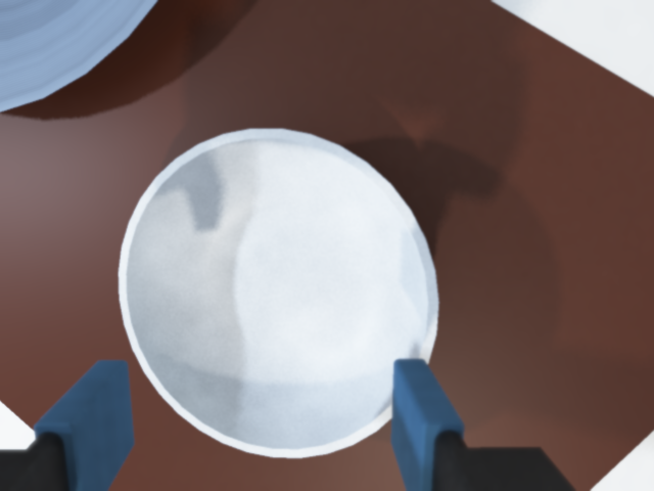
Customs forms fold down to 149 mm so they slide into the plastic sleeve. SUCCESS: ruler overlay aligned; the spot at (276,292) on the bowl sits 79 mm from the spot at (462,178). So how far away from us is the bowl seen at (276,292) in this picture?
175 mm.
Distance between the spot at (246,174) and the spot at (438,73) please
Straight line: 74 mm.
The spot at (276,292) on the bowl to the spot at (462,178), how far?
I get 79 mm.
